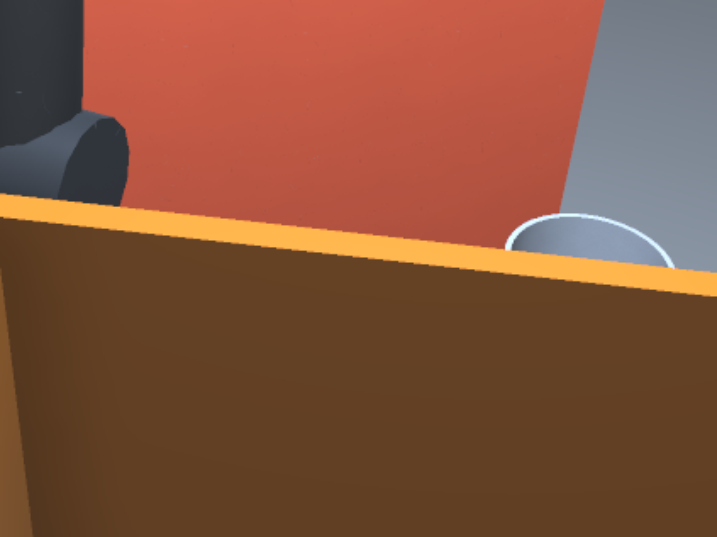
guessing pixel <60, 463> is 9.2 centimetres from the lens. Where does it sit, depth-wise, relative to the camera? About 44.6 centimetres from the camera.
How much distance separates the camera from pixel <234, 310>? Pixel <234, 310> sits about 39.4 centimetres away.
